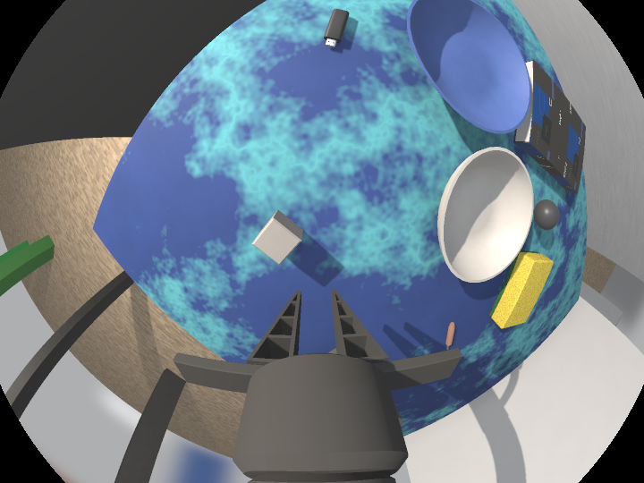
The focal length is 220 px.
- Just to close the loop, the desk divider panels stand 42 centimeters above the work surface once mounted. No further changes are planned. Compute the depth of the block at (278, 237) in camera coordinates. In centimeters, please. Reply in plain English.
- Around 16.4 cm.
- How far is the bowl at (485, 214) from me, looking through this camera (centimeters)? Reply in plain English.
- 18.9 cm from the camera.
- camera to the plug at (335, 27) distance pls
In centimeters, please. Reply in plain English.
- Somewhere near 12 cm.
